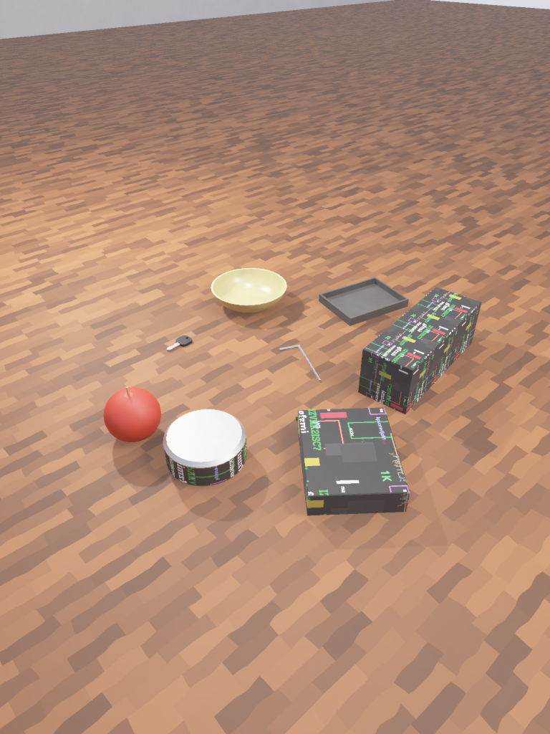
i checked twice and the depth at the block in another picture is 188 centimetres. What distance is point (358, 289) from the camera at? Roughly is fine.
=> 88 centimetres
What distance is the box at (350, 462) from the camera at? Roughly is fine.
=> 56 centimetres
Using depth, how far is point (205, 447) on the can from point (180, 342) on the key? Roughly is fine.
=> 24 centimetres
